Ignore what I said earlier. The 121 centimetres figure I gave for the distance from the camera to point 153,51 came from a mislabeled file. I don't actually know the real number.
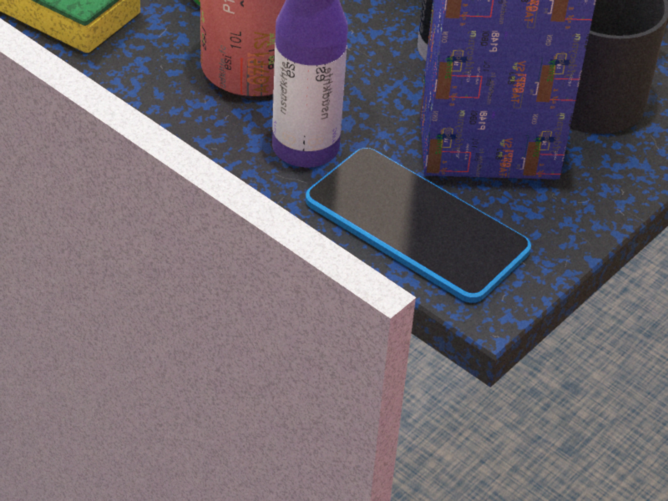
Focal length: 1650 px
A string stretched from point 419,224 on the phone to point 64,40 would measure 31.1 centimetres.
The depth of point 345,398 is 90.4 centimetres.
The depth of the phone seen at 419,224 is 108 centimetres.
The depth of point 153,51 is 120.4 centimetres.
